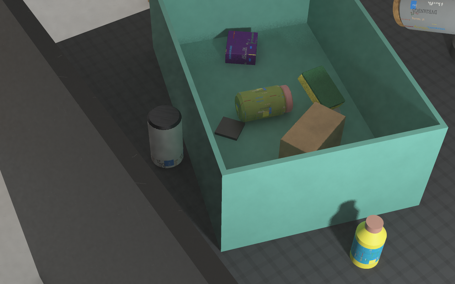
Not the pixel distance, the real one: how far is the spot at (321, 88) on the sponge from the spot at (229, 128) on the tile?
0.7 feet.
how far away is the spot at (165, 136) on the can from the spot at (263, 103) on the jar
0.8 feet.
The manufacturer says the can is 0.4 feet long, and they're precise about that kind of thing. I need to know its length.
0.4 feet.
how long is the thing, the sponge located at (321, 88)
0.3 feet.
